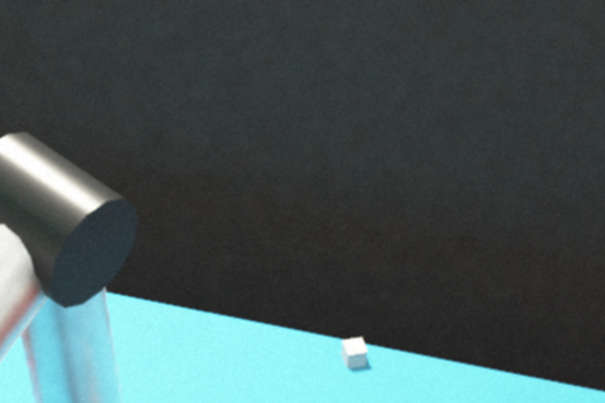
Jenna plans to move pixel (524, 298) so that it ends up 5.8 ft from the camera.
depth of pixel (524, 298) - 9.6 ft
